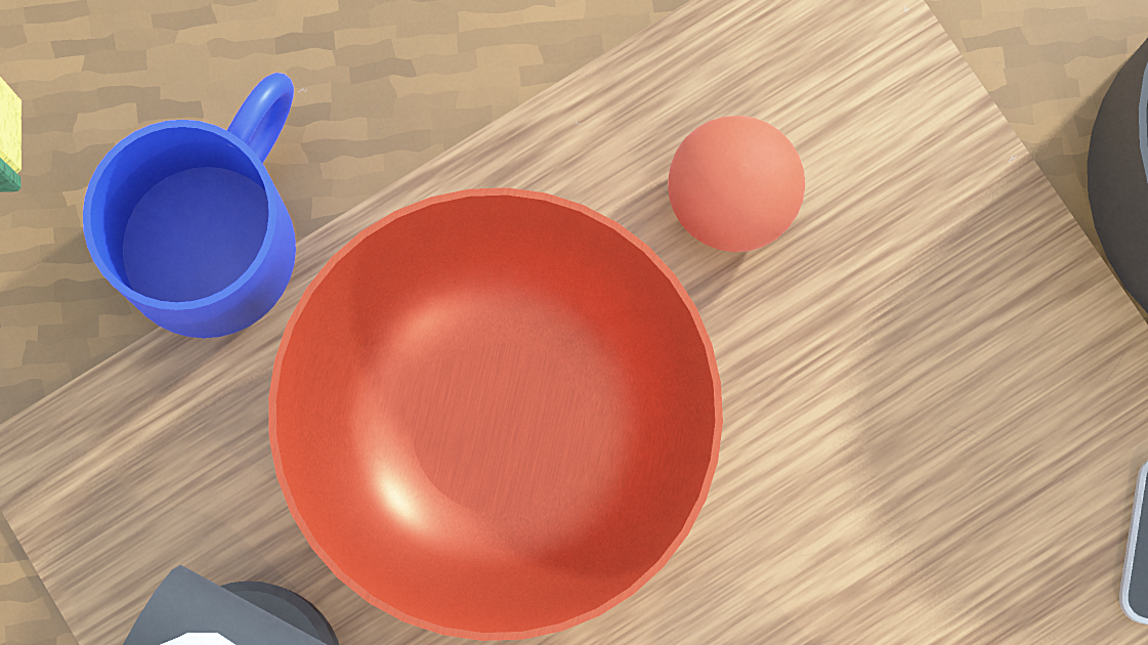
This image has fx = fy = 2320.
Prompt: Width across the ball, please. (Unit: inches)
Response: roughly 2.2 inches

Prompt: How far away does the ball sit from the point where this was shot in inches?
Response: roughly 36.9 inches

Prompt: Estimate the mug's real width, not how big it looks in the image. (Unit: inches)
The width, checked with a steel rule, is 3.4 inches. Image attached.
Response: 3.4 inches

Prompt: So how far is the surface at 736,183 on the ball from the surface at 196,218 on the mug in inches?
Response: roughly 9.9 inches

